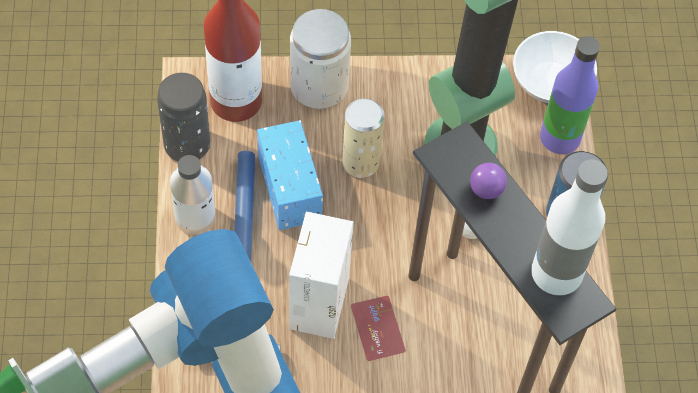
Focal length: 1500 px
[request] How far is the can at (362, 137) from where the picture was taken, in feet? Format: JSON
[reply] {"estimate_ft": 6.6}
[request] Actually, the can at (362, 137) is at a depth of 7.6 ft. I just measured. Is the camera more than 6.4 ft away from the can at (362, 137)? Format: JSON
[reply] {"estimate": true}
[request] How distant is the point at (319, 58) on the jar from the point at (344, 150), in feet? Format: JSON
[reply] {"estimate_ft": 0.5}
